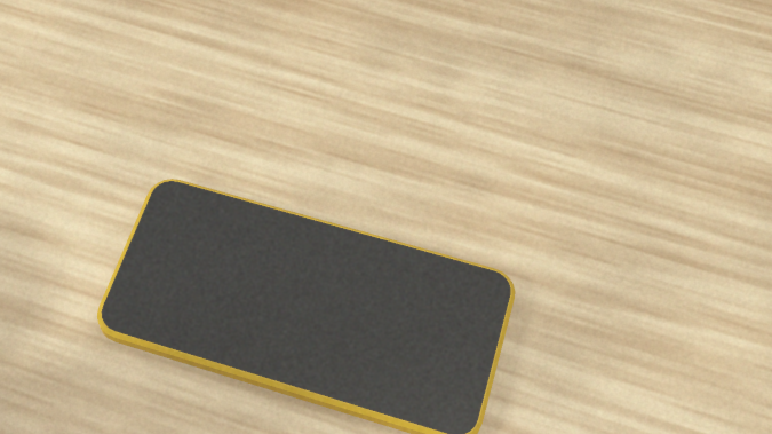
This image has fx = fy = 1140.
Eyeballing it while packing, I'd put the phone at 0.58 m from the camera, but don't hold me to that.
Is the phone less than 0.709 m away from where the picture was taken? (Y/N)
Y
